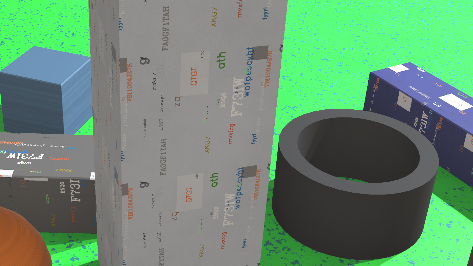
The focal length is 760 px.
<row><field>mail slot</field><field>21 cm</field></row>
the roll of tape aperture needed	9.5 cm
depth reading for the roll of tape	43.3 cm
